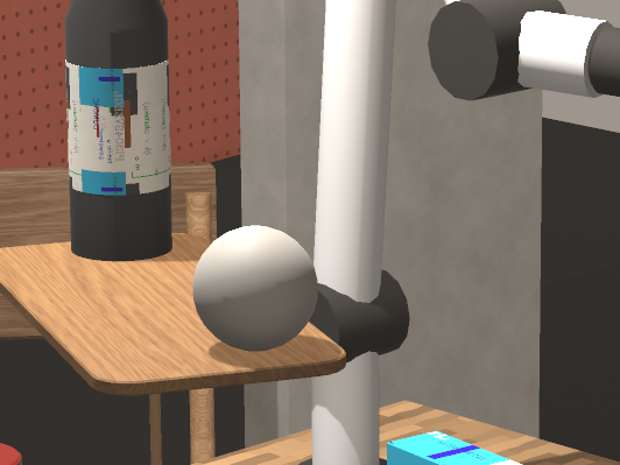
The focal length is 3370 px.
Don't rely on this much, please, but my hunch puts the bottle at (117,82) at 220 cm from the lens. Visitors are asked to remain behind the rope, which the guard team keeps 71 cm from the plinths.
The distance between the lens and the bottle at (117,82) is 196 cm.
